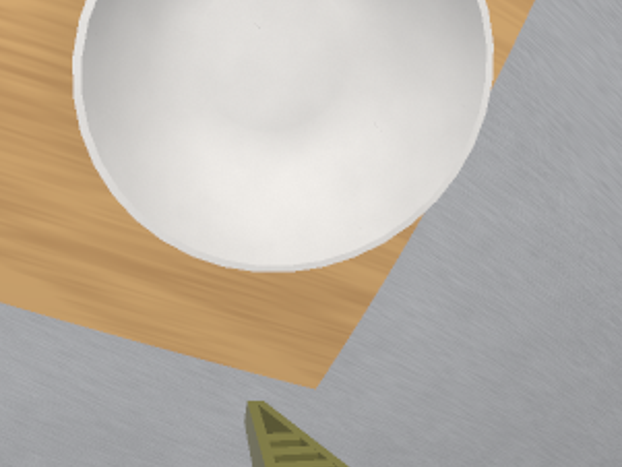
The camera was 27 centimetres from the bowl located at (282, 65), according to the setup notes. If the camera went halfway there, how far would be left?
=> 13.5 centimetres
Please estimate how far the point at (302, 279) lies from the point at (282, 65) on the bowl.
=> 10.3 centimetres
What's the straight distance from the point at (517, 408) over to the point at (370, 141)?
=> 21.6 centimetres
